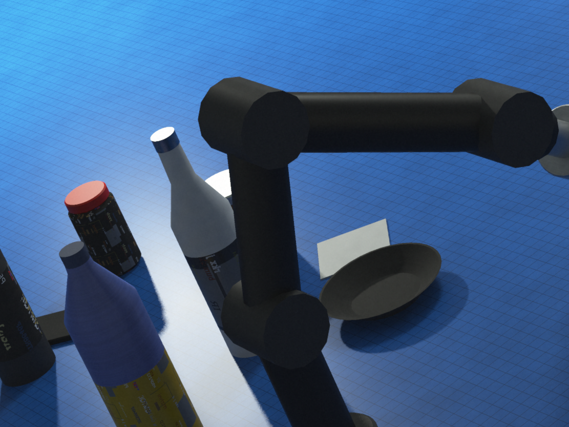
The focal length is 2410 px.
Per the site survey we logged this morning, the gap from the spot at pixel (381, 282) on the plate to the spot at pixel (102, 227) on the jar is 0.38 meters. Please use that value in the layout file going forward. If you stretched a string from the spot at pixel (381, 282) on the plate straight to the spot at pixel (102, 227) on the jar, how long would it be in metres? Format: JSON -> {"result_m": 0.38}
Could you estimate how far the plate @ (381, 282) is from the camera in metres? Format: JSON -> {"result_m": 2.51}
